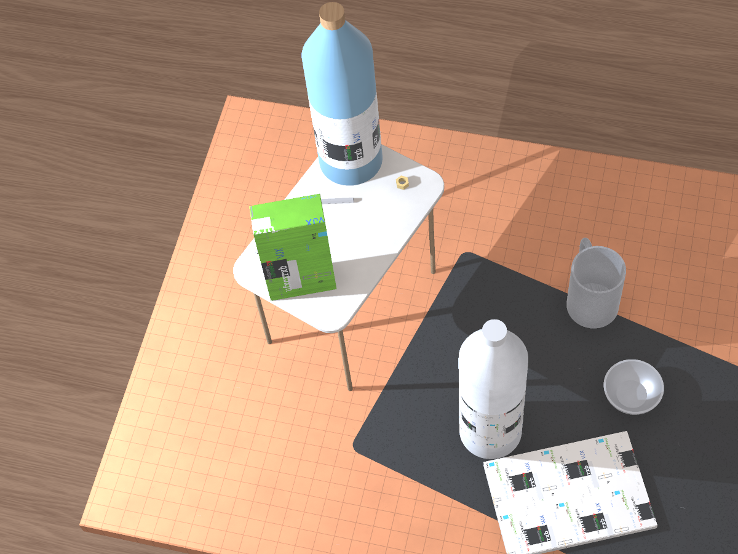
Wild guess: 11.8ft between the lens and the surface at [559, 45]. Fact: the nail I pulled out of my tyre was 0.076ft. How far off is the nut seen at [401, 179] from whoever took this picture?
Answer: 6.2ft
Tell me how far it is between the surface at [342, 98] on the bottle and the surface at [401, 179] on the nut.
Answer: 0.7ft
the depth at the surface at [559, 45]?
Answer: 10.8ft
